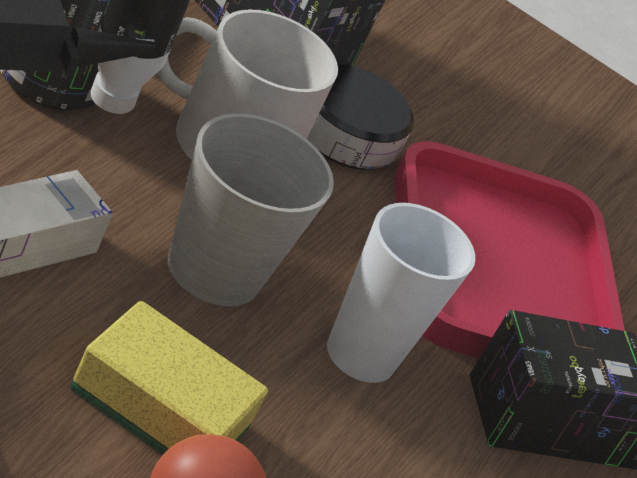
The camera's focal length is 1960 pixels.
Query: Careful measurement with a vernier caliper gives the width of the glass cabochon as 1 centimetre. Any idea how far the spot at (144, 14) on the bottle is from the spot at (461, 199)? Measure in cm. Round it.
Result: 33
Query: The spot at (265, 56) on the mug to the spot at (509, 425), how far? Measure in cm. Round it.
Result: 33
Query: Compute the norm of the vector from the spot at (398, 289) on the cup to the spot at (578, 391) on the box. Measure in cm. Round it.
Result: 14
